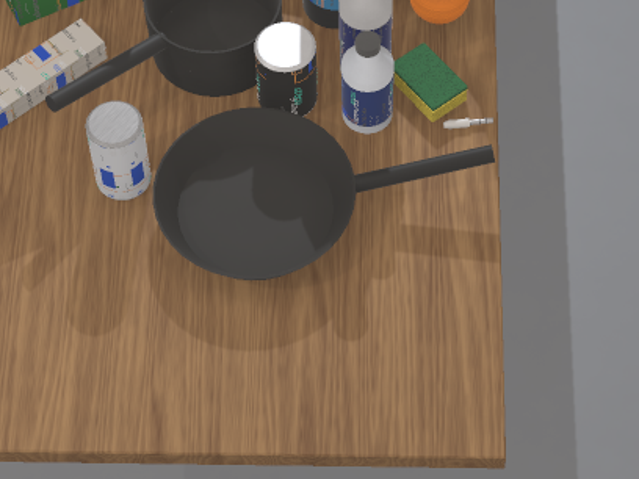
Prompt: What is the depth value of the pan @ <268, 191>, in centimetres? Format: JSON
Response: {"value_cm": 247}

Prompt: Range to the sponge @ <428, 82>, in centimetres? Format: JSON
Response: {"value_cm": 251}

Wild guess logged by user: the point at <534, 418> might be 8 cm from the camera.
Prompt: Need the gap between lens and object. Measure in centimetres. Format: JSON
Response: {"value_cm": 307}

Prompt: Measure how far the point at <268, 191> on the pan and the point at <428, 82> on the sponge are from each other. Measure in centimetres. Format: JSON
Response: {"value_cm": 24}

